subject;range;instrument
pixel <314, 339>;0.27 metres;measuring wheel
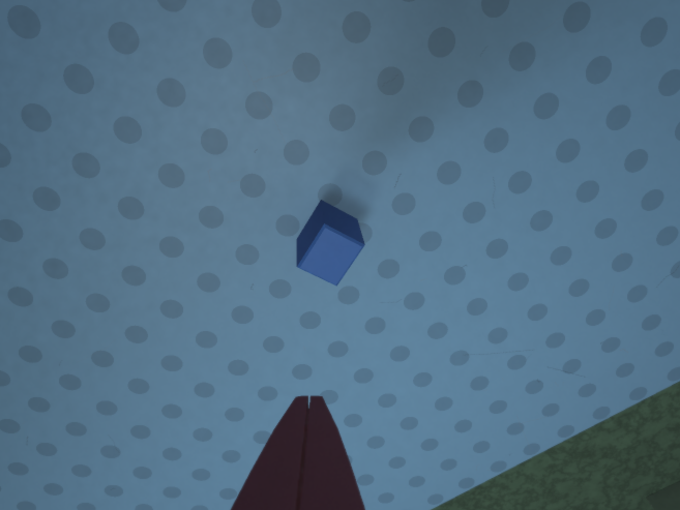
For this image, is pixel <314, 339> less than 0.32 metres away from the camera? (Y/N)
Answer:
Y
